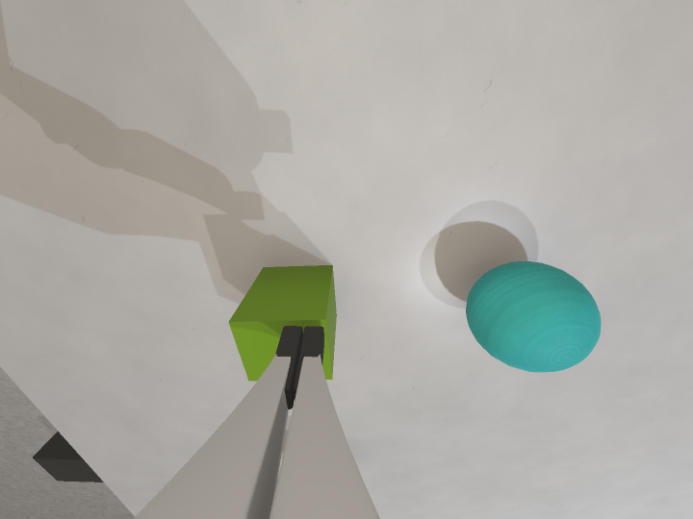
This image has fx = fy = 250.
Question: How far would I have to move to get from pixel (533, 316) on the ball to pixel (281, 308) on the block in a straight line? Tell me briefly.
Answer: About 13.2 cm apart.

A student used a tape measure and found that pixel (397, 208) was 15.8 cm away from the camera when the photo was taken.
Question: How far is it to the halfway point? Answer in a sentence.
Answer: That would be 7.9 cm.

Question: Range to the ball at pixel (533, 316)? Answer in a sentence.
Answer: The depth is 12.6 cm.

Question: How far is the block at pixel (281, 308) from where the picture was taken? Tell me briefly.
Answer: Depth: 13.6 cm.

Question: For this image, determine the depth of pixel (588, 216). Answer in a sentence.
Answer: That's 15.9 cm.

